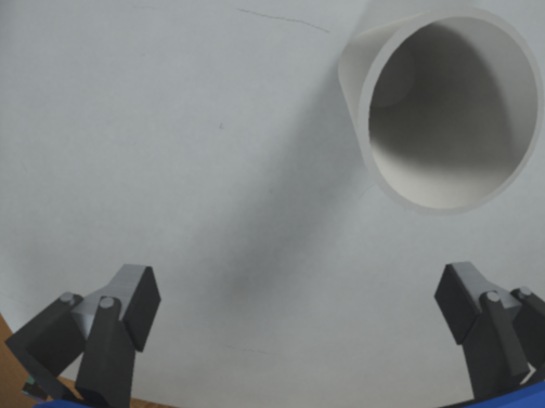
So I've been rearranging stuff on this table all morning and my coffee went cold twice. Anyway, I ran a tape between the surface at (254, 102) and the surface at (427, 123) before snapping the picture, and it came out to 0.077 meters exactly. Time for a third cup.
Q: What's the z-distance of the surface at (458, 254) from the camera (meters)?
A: Approximately 0.191 meters.
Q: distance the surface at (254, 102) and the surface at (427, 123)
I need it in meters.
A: 0.077 meters.
